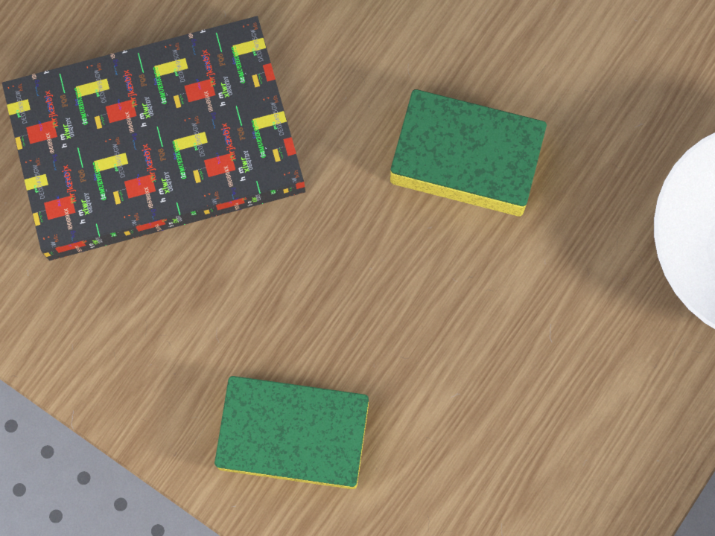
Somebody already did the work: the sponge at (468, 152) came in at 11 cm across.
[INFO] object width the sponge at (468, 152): 11 cm.
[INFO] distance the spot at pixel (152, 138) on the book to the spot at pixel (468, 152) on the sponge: 25 cm.
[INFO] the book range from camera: 118 cm.
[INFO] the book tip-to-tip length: 21 cm.
